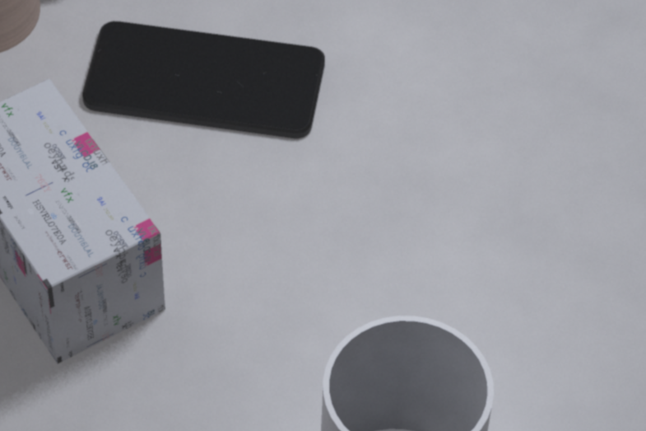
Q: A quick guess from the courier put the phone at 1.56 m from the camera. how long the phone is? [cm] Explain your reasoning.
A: Distance ≈ 140.2 cm
Edges: (90, 63), (318, 94)
Size in pixels = √((318 − 90)² + (94 − 63)²) = 230 px
Focal length ≈ 2300 px
Physical size = distance × size in pixels ÷ focal length = 140.2 × 230 ÷ 2300 = 14.0 cm
